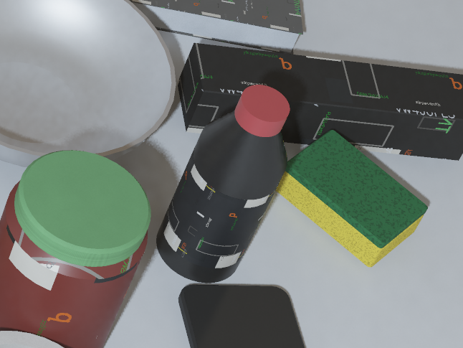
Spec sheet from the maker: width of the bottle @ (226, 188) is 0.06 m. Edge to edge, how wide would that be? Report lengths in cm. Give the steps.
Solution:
Actual size ≈ 6.0 cm, as given
No estimate is needed, so the answer is 6.0 cm.
